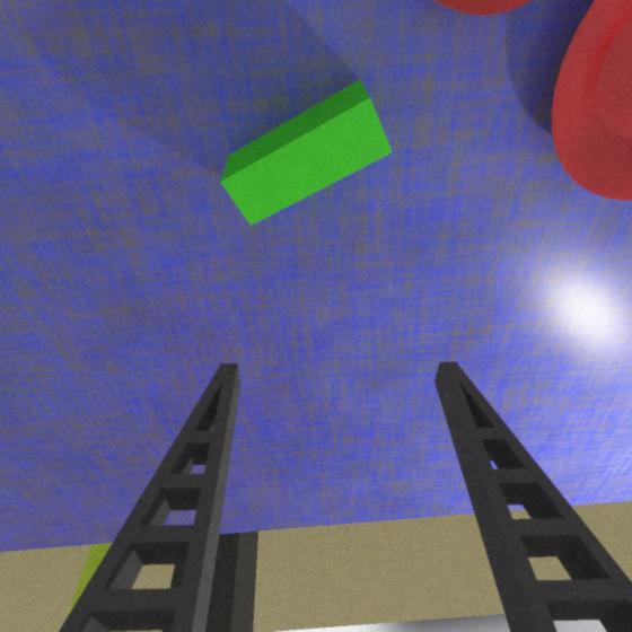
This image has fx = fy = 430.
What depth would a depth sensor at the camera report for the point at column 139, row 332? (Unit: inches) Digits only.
14.4
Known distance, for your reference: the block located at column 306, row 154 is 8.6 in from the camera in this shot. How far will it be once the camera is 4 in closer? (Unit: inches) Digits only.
4.6
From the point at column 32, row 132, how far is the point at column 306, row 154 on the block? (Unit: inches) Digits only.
6.3
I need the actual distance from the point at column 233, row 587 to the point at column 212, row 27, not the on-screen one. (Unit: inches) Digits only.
48.4
